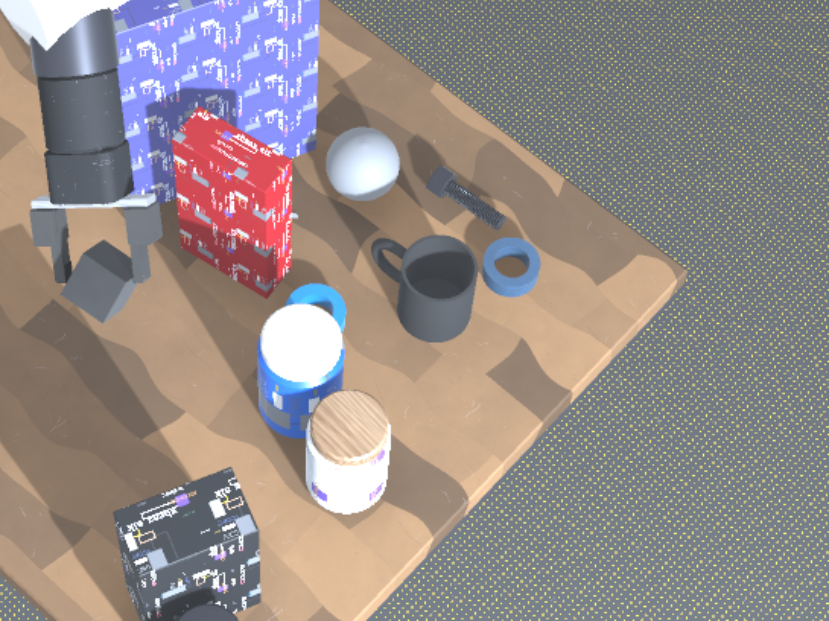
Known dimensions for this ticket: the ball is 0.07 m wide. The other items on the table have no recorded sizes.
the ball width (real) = 0.07 m
